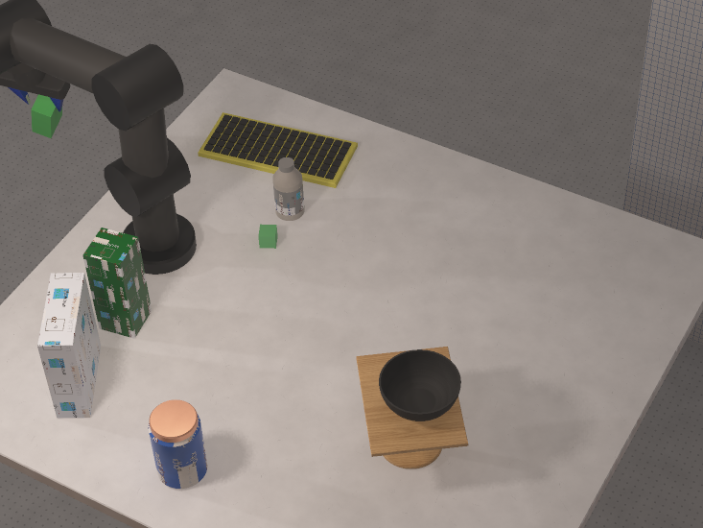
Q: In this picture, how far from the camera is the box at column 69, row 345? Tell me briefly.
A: Close to 8.5 ft.
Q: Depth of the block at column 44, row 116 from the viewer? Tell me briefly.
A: The block at column 44, row 116 sits about 10 ft away.
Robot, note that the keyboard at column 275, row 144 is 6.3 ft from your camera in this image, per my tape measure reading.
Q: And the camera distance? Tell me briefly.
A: I'll go with the given 6.3 ft.
